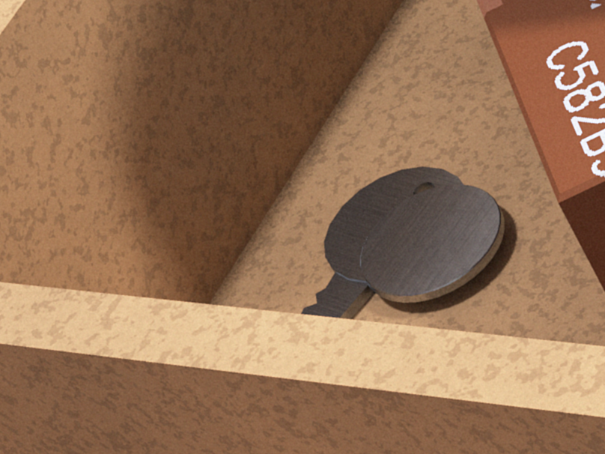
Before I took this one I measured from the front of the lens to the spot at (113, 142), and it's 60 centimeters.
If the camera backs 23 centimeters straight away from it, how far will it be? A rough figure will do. 83 centimeters.
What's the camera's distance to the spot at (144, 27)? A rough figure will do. ~60 centimeters.
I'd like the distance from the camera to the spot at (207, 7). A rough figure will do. ~62 centimeters.
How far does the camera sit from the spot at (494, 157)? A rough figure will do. ~62 centimeters.
